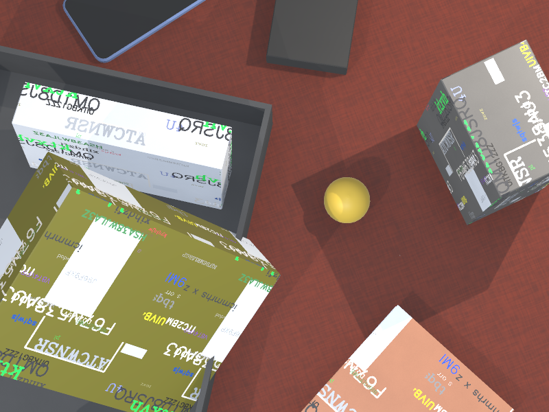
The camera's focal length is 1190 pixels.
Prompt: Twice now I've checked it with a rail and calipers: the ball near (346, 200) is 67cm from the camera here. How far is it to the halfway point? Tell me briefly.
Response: Going by the figure you gave, it's 33.5cm.

